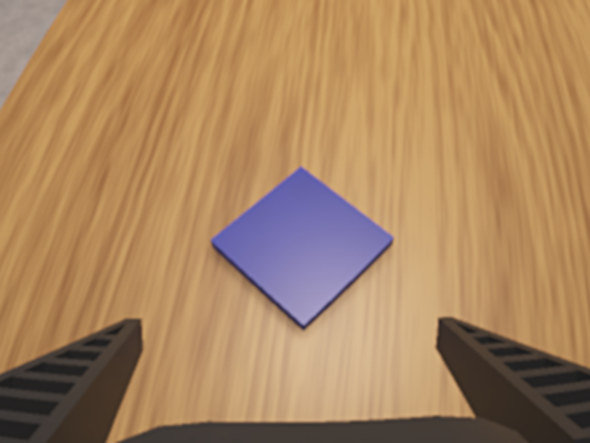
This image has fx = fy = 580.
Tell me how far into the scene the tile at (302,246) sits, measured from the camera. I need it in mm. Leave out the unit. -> 304
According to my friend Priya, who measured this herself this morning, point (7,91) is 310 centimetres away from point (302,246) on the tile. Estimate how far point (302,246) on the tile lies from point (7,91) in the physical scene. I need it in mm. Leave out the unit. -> 3100
